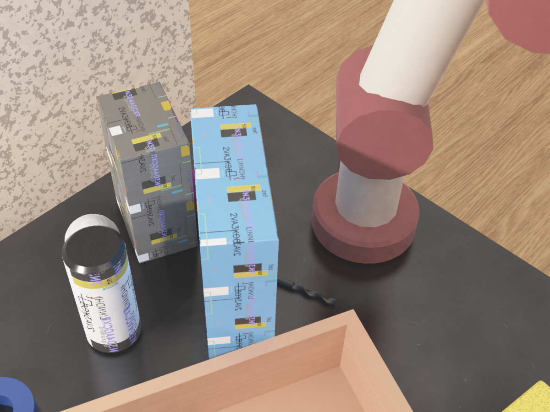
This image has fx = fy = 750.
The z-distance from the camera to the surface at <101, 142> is 103.3 centimetres.
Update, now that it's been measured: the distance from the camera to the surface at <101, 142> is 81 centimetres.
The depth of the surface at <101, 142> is 81 centimetres.
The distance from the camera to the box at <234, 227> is 43.6 centimetres.
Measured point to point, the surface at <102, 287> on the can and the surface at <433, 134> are 114.9 centimetres apart.
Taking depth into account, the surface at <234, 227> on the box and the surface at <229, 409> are 16.4 centimetres apart.
